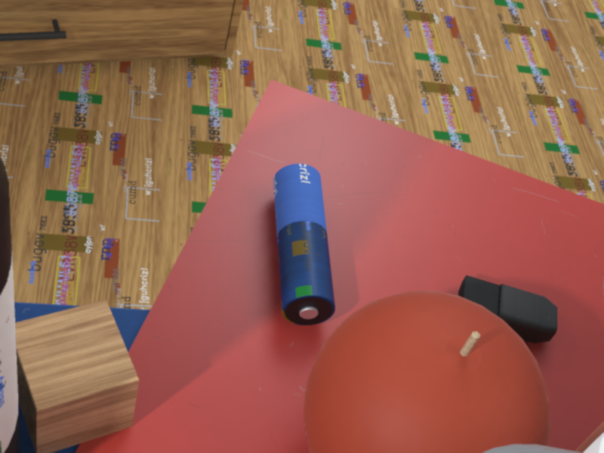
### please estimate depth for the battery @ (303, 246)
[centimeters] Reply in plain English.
Somewhere near 35.8 cm.

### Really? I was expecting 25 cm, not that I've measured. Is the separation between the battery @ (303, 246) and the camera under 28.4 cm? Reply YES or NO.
NO

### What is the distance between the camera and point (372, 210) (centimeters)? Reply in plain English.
Somewhere near 40.8 cm.

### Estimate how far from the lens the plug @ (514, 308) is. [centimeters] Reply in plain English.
Its depth is about 37.3 cm.

